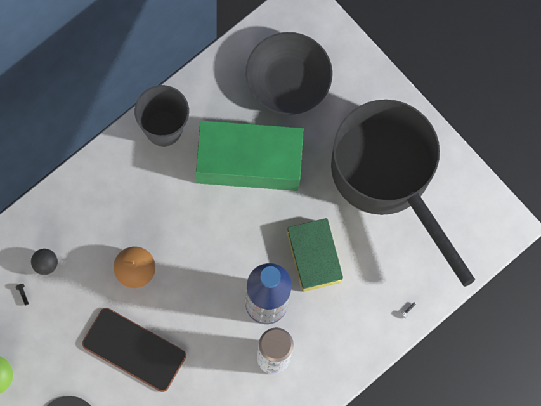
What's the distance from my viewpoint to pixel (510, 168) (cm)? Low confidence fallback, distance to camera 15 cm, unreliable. 368
